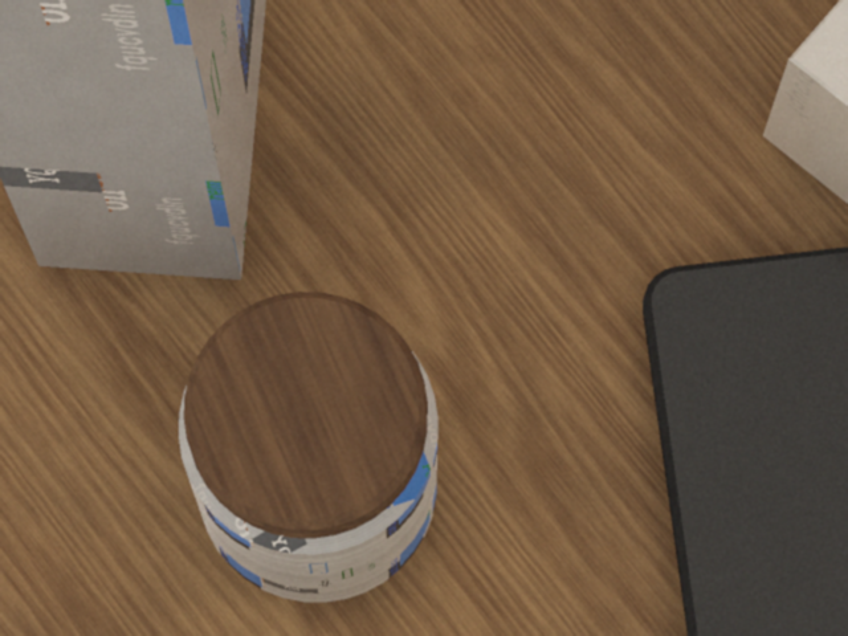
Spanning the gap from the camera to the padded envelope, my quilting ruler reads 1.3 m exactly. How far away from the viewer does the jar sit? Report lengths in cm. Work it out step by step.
Real span ≈ 6.1 cm
Endpoints: (193, 486), (435, 405)
Apparent span = √((435 − 193)² + (486 − 405)²) = 255 px
Focal length ≈ 3220 px
Distance from the camera = focal length × real span ÷ apparent span = 3220 × 6.1 ÷ 255 = 77.0 cm
